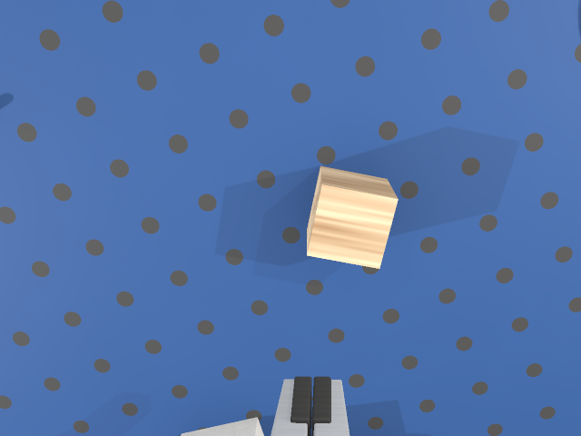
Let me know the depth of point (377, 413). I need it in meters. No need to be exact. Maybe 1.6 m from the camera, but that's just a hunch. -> 0.31 m.
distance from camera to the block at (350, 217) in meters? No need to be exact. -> 0.23 m.
